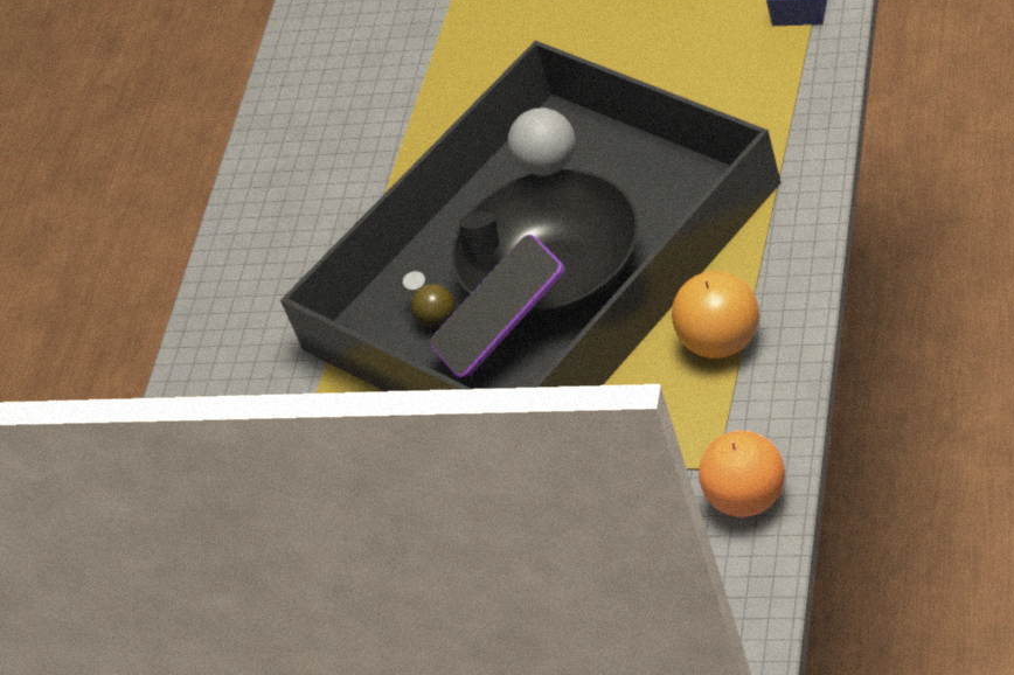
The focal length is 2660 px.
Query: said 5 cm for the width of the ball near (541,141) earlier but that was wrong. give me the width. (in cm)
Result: 7
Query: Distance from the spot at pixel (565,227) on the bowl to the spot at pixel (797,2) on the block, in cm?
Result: 35
